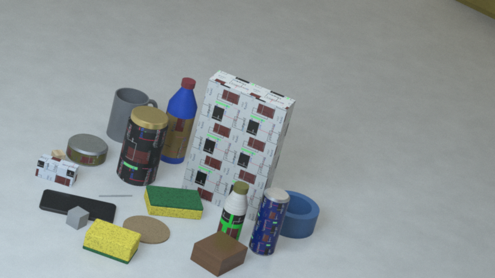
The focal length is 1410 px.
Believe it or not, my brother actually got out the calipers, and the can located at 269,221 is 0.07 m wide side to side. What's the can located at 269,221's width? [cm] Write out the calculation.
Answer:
Real span ≈ 7.0 cm (given)
So the width is 7.0 cm.
